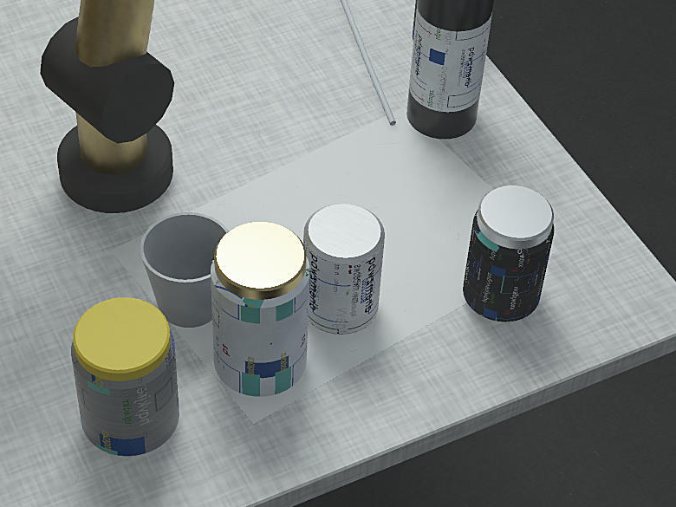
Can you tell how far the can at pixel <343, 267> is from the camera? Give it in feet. 4.5 feet.
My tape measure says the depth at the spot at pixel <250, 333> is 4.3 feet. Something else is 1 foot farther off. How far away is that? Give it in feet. 5.3 feet.
